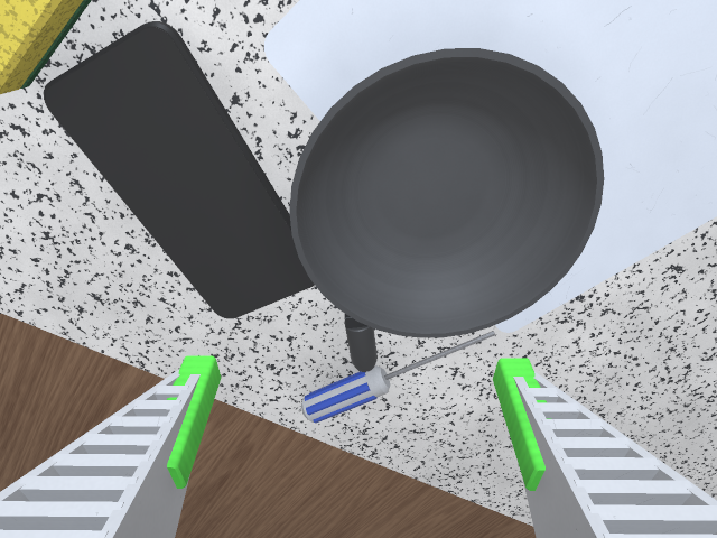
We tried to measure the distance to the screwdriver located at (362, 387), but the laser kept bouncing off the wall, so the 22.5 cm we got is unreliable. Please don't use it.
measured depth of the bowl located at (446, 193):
23 cm.
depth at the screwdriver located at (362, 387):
28.5 cm.
